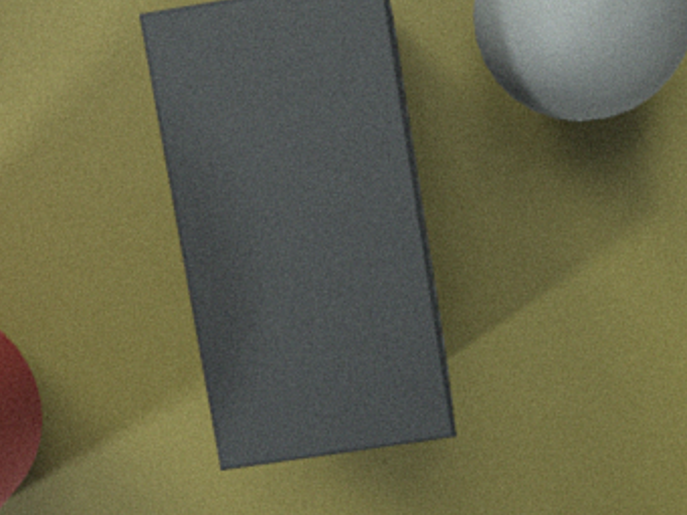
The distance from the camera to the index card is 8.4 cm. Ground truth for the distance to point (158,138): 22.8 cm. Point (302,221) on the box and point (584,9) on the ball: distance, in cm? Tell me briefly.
I get 6.7 cm.
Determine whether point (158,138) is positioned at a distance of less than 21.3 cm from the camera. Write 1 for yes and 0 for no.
0
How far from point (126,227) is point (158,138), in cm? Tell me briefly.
Straight line: 2.4 cm.
